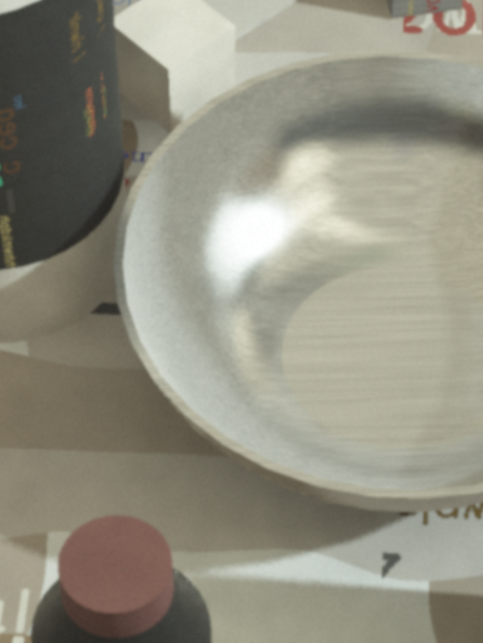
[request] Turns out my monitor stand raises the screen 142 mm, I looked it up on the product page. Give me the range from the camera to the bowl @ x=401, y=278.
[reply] Approx. 797 mm.
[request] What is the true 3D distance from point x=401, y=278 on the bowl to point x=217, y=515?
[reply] Approx. 115 mm.
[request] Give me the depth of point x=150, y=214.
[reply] Approx. 760 mm.
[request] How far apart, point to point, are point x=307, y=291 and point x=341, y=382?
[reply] Approx. 41 mm.
